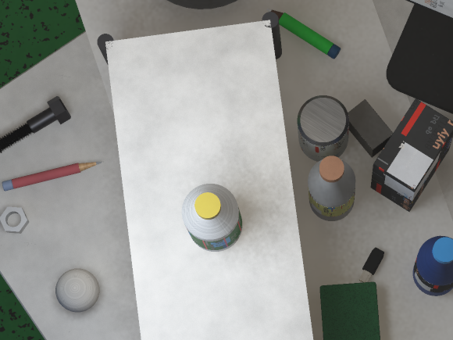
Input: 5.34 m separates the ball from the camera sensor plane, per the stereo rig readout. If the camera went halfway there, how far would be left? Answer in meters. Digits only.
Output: 2.67
